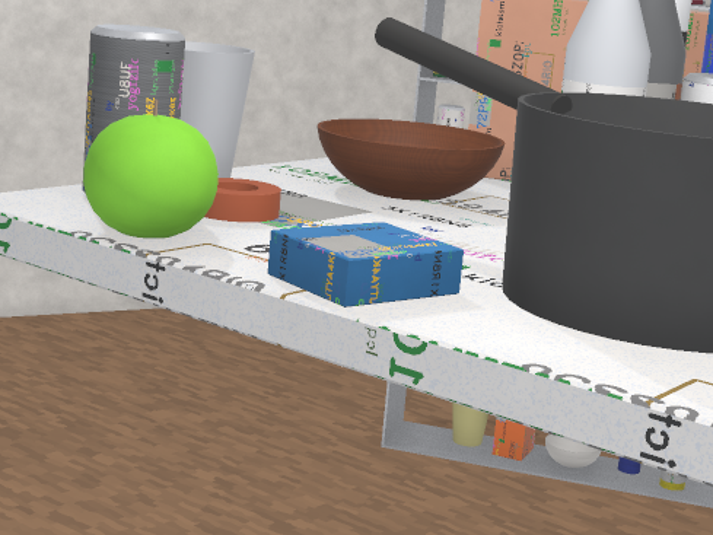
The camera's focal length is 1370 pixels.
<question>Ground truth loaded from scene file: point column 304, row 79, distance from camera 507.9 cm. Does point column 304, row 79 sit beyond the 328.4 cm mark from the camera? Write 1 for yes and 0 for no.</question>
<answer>1</answer>
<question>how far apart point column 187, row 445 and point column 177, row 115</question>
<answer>251.3 cm.</answer>
